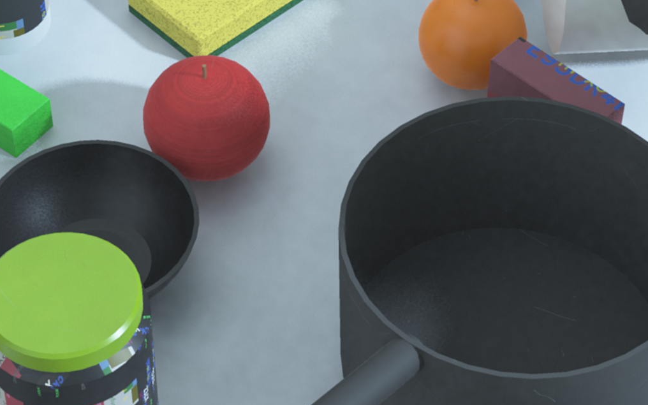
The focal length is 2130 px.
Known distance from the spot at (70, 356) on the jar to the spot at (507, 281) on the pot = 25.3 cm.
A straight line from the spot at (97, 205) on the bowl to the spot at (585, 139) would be 23.4 cm long.
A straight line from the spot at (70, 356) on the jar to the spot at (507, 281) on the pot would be 25.3 cm long.
